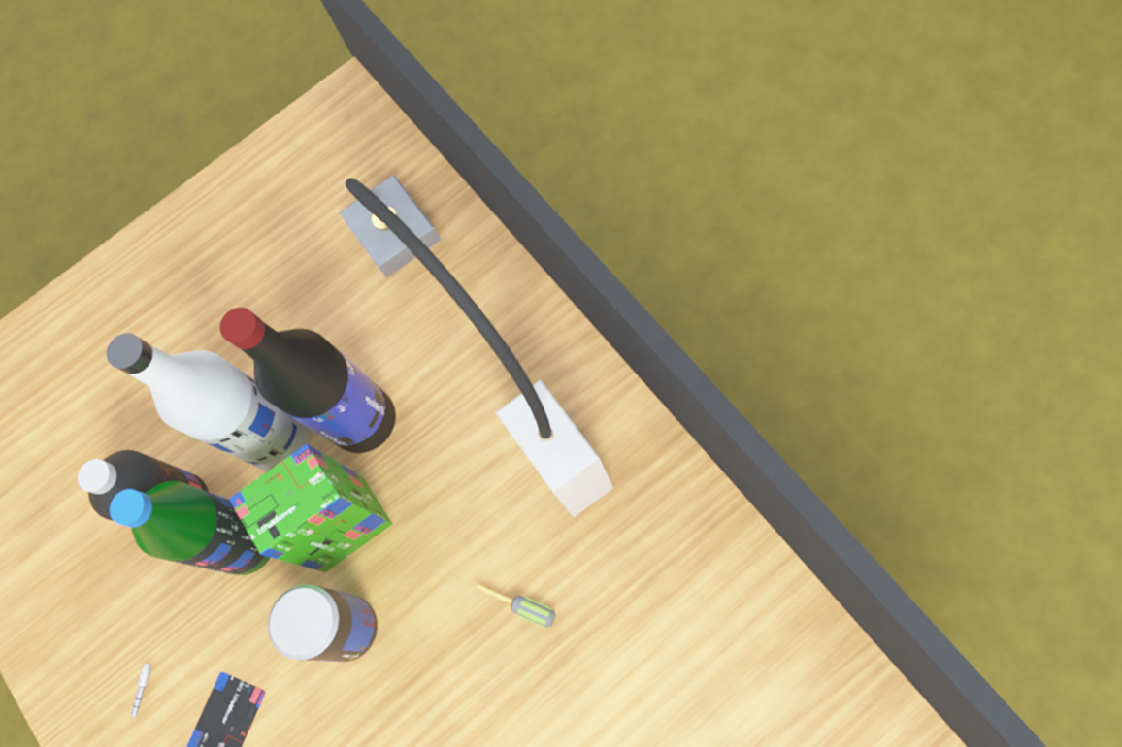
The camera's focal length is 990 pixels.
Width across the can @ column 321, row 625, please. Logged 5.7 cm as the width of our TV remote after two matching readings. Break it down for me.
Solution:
Depth ≈ 88.5 cm
Edge pixels: (321, 660), (324, 588)
Size in the image = √((324 - 321)² + (660 - 588)²) = 72 px
Physical size = depth · size in the image / focal length = 88.5 · 72 / 990 = 6.4 cm
